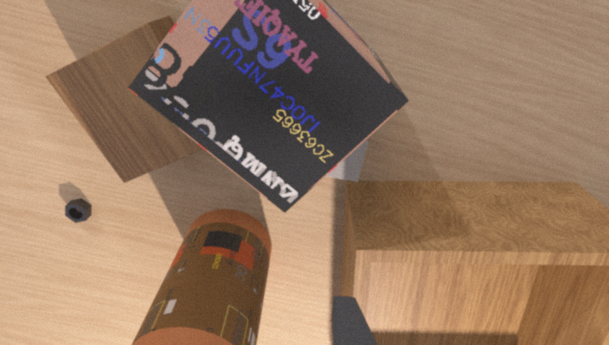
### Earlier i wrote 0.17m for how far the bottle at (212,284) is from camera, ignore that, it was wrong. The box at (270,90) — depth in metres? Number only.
0.13

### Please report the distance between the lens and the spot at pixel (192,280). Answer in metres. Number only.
0.19

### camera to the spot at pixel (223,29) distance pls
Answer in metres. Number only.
0.12

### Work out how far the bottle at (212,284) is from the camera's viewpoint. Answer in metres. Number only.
0.19

